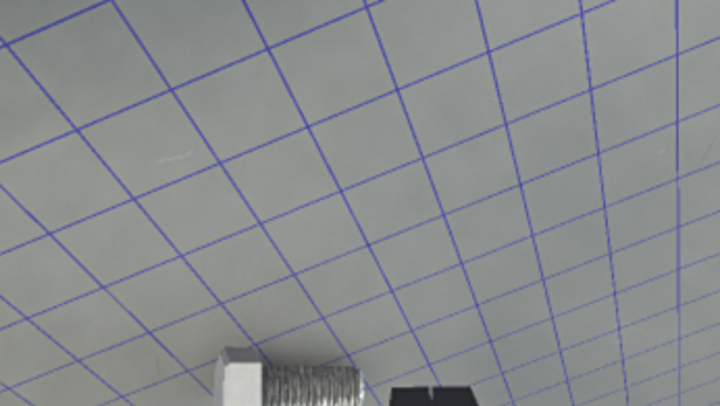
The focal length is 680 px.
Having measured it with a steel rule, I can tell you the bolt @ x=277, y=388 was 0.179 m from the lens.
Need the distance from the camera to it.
0.179 m
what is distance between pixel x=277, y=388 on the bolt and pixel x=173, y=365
~0.029 m
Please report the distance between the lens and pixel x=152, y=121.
~0.133 m
